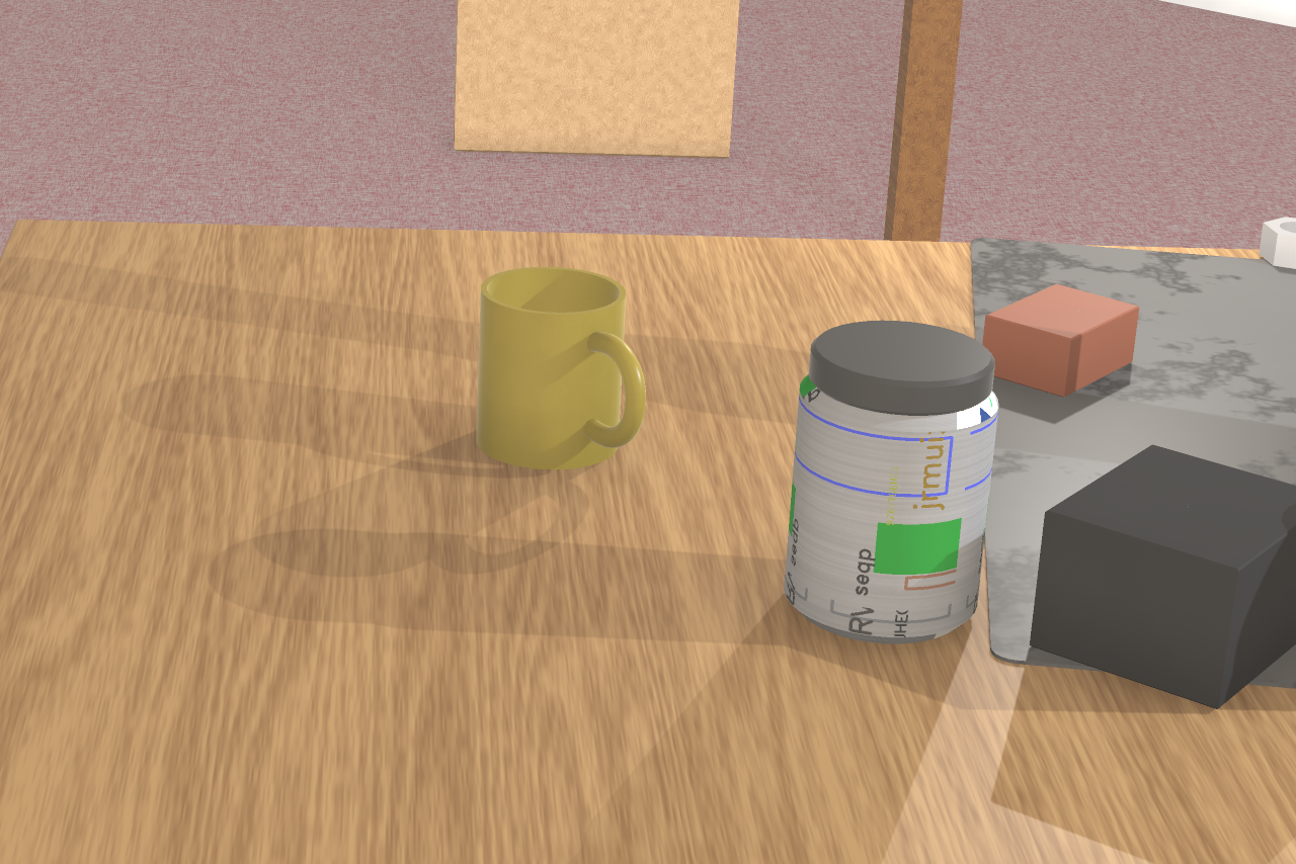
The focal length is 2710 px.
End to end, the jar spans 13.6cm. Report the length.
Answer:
13.6cm
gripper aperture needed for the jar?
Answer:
8.2cm
